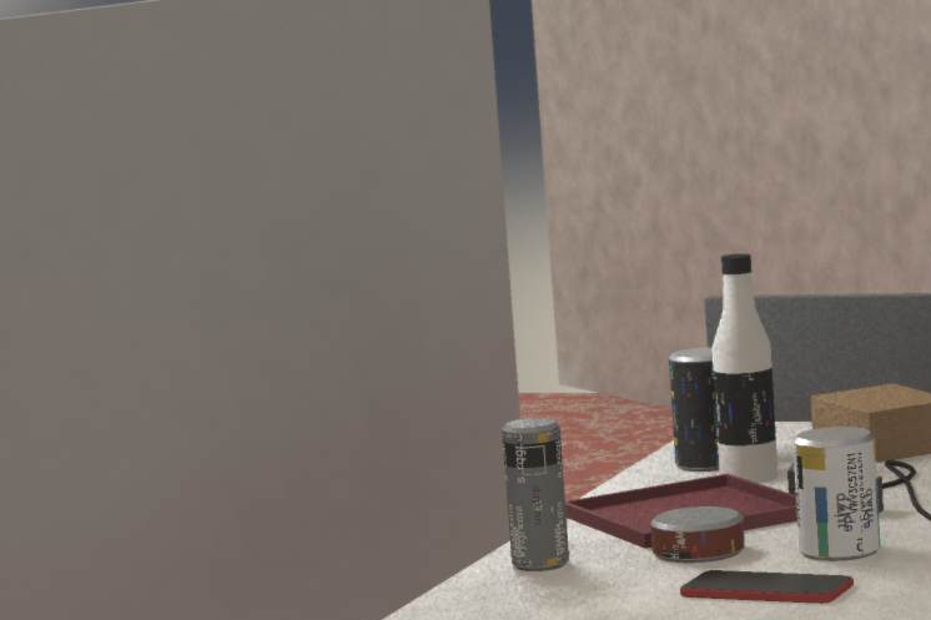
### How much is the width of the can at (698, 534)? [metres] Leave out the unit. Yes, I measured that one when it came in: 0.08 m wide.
0.08

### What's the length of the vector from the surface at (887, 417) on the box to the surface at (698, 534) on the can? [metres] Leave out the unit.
0.44

